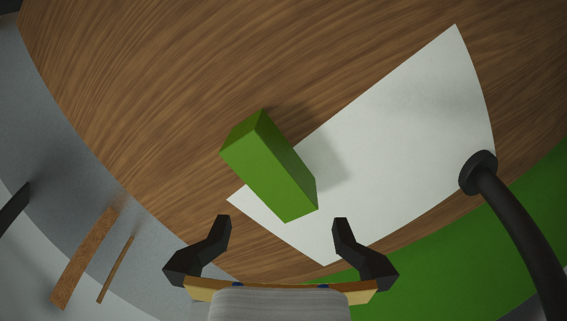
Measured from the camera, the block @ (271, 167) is 0.23 m away.
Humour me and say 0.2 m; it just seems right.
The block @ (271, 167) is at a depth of 0.23 m.
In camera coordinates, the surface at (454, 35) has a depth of 0.19 m.
